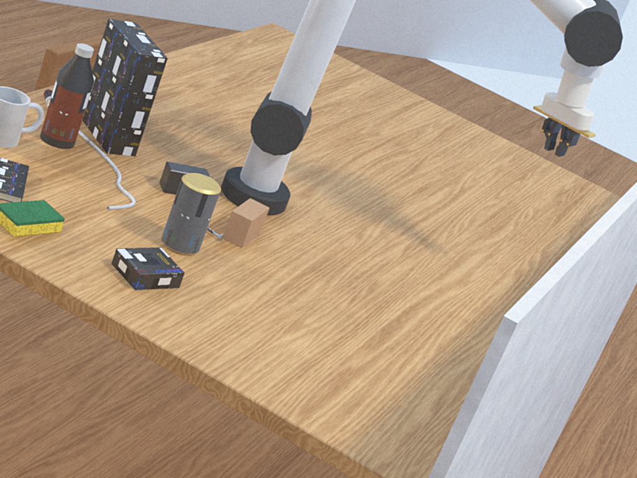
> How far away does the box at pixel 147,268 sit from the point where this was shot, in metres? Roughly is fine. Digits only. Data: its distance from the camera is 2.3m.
2.3
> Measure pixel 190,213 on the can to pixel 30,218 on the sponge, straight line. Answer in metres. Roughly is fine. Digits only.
0.3
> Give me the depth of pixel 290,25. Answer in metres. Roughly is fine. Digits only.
6.6
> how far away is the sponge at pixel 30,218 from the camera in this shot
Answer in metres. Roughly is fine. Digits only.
2.3
